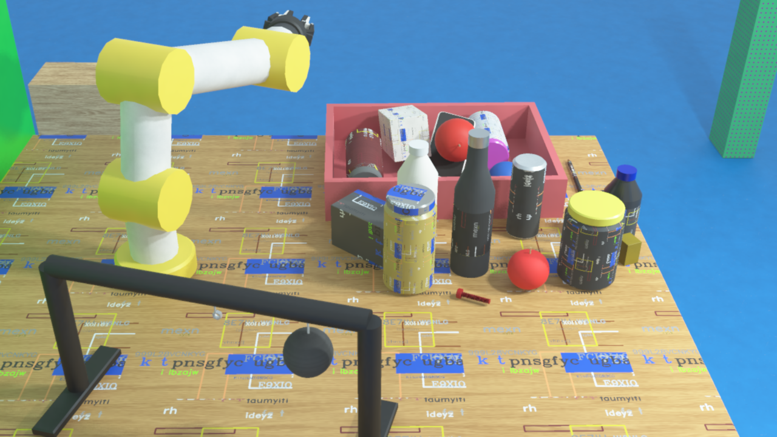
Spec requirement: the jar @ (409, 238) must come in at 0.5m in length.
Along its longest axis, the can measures 0.14m.
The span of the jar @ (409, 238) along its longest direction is 0.16m.
